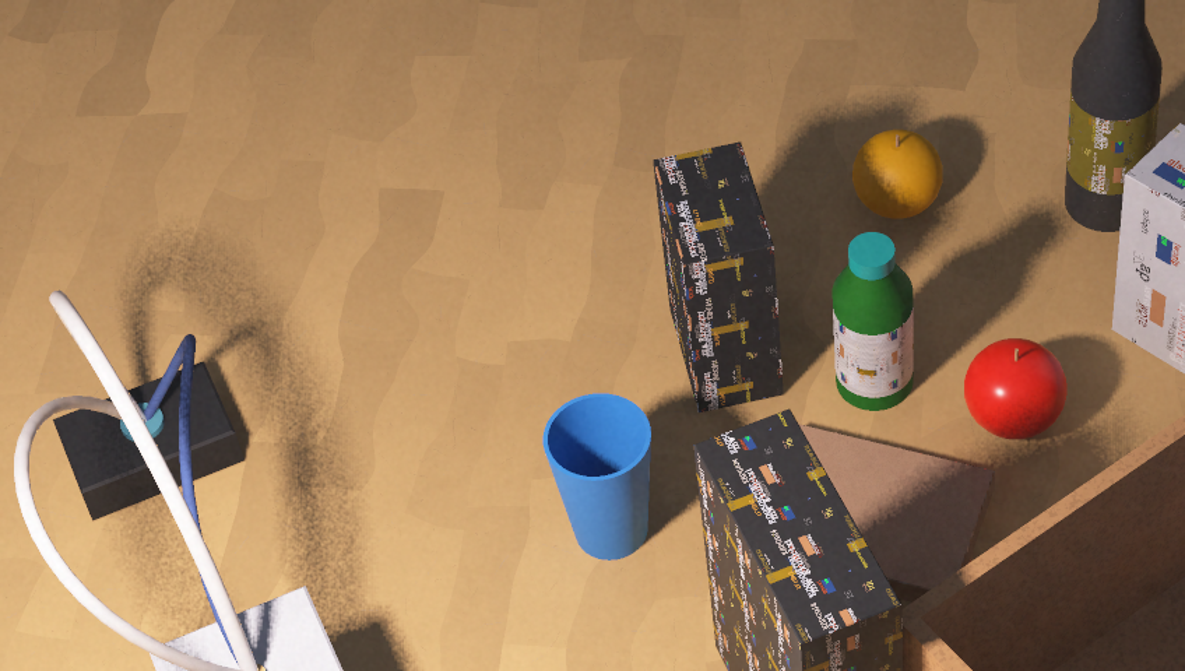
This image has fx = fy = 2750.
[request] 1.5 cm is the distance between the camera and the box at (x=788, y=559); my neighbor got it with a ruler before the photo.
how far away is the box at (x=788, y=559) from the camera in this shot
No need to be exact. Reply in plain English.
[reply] Roughly 1.5 metres. The 1.5 cm figure must have the wrong number or unit.
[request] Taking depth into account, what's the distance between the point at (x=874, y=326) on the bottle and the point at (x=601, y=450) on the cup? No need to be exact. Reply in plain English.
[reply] Roughly 0.2 metres.
